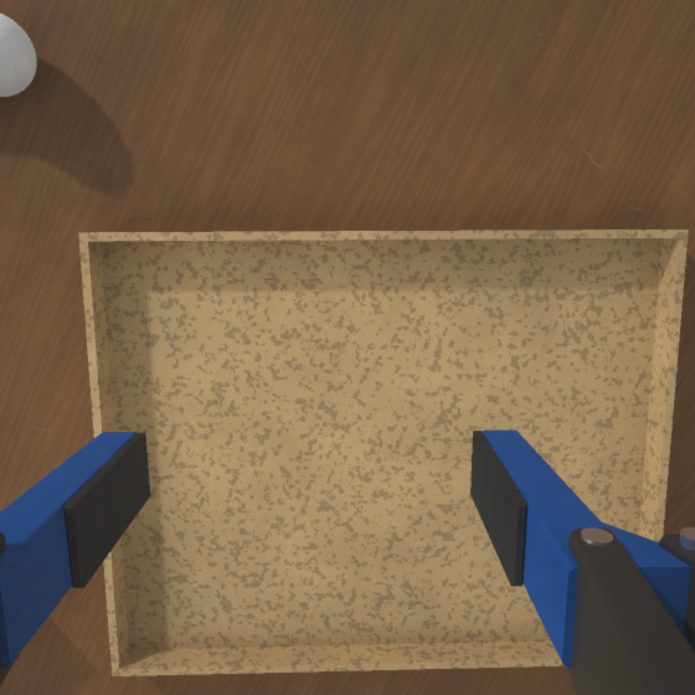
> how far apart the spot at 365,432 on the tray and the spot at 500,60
0.159 m
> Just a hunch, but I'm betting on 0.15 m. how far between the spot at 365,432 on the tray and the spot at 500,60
0.159 m
